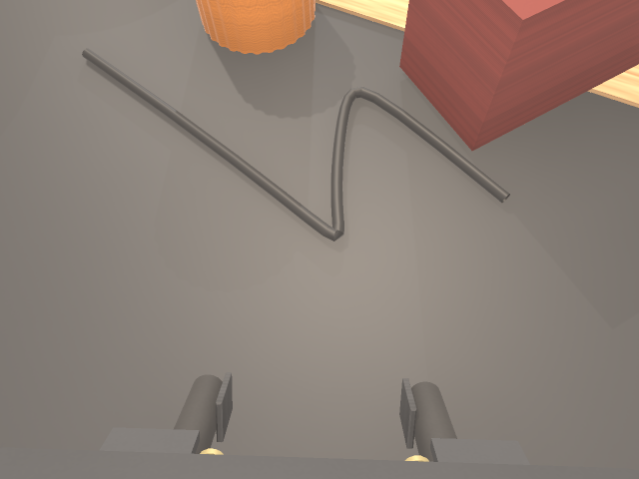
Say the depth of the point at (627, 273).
17 centimeters.
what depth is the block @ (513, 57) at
15.1 centimeters.
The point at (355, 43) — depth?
21.6 centimeters.
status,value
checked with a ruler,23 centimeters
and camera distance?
23 centimeters.
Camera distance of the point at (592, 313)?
17.5 centimeters.
